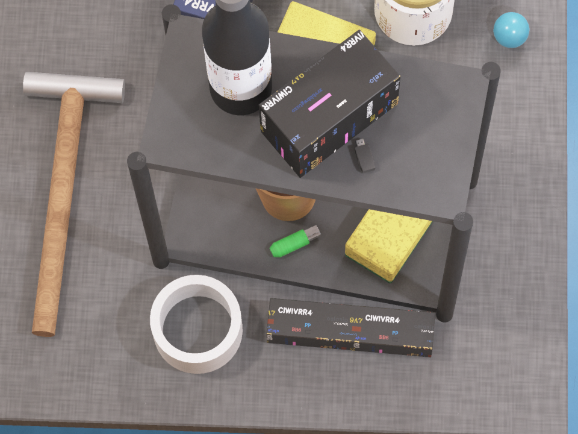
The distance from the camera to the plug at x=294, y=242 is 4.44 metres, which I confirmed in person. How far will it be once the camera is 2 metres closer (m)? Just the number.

2.44

